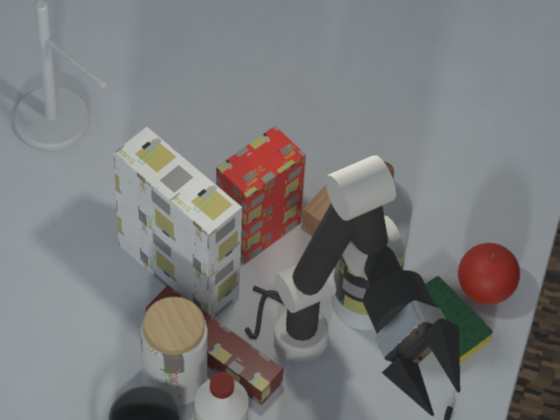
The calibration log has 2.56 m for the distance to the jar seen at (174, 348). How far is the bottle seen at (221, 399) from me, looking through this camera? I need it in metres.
2.53 m
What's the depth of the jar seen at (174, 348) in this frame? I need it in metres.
2.56 m
